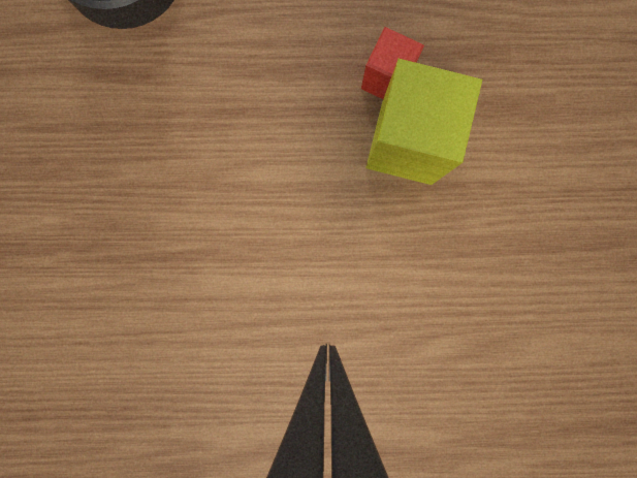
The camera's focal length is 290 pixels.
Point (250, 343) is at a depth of 206 millimetres.
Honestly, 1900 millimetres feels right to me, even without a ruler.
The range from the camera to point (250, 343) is 206 millimetres.
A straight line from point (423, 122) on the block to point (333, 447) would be 160 millimetres long.
